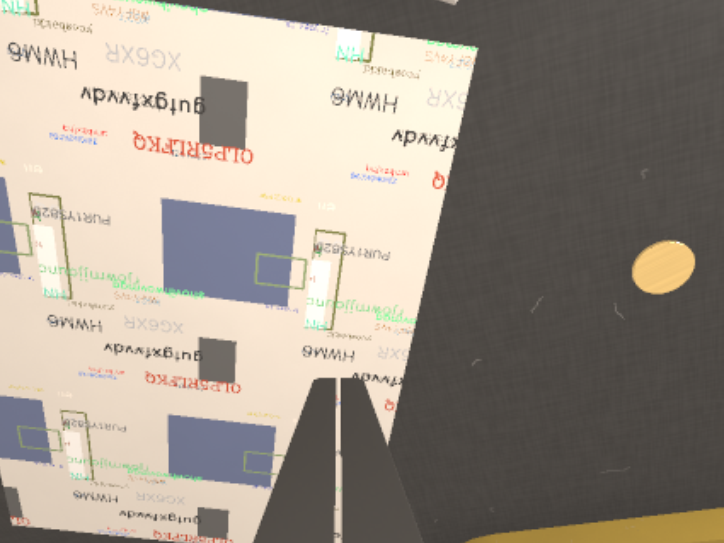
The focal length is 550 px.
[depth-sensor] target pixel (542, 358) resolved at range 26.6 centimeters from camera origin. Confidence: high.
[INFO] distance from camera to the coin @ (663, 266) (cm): 24
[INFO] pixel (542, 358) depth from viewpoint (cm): 26.6
